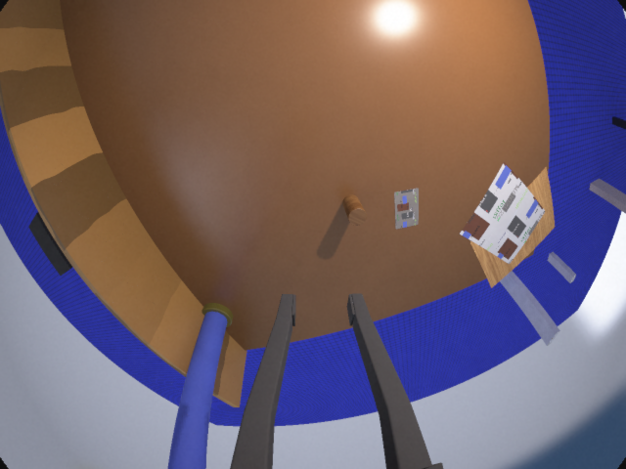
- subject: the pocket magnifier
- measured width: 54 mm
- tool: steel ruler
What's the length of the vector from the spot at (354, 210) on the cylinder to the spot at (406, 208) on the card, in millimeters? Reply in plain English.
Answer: Roughly 143 mm in a straight line.
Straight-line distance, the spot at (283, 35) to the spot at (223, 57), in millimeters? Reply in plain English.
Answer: Approximately 104 mm.
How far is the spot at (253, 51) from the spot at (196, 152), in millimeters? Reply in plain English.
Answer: It's about 208 mm.
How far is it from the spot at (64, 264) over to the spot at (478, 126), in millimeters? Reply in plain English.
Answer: About 1953 mm, straight-line.
